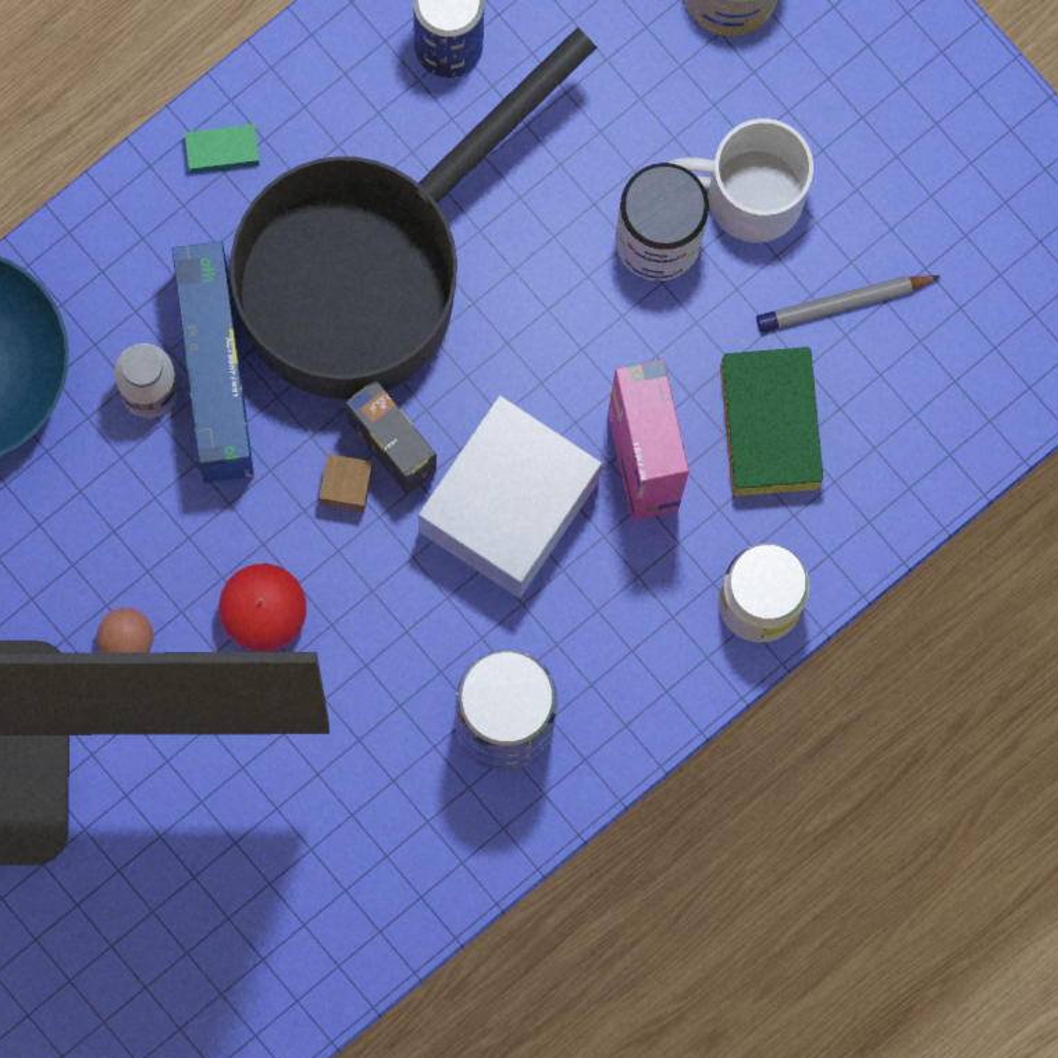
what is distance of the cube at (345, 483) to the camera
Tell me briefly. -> About 3.91 m from the camera.
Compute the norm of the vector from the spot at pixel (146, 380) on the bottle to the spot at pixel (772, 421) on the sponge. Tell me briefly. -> Estimated: 0.47 m.
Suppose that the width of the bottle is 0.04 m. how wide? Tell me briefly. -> 0.04 m
